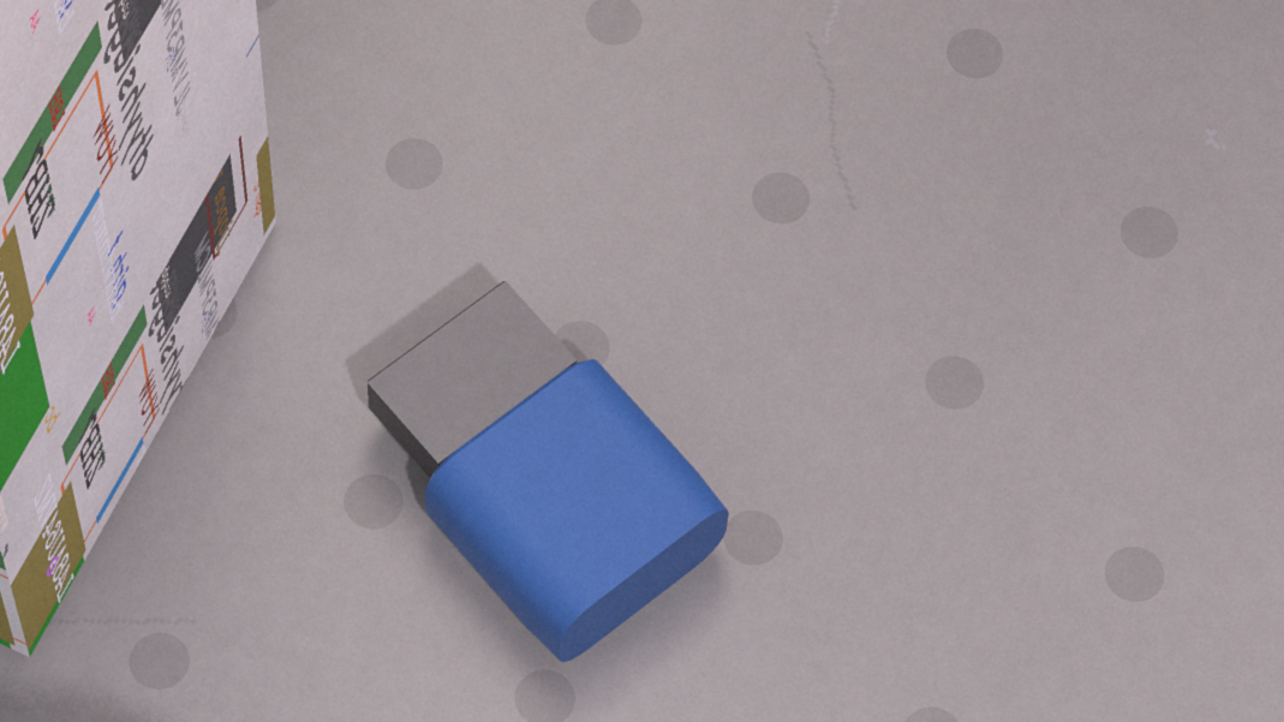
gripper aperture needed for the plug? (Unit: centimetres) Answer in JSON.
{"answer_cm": 2.7}

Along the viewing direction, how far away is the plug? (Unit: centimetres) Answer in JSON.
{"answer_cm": 49.1}

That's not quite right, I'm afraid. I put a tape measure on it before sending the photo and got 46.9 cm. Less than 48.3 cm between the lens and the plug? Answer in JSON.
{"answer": true}

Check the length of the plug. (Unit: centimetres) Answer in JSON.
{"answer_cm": 4}

